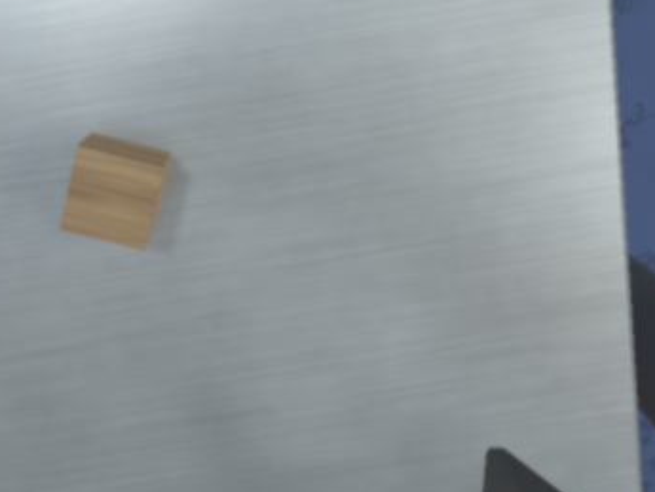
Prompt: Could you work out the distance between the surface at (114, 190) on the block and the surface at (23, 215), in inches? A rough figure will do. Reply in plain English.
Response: The vector from the surface at (114, 190) on the block to the surface at (23, 215) has a length of 2 inches.

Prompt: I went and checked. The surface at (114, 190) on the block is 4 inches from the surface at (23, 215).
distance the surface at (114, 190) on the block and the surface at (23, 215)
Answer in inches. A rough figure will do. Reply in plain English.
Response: A straight line from the surface at (114, 190) on the block to the surface at (23, 215) would be 4 inches long.

